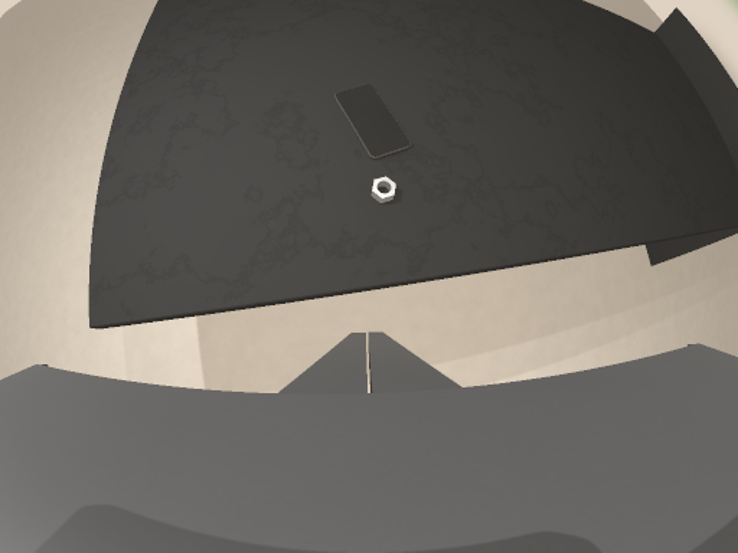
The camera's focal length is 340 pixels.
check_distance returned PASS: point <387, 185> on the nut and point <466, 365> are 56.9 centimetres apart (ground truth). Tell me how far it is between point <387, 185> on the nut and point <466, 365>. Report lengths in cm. 56.9 centimetres
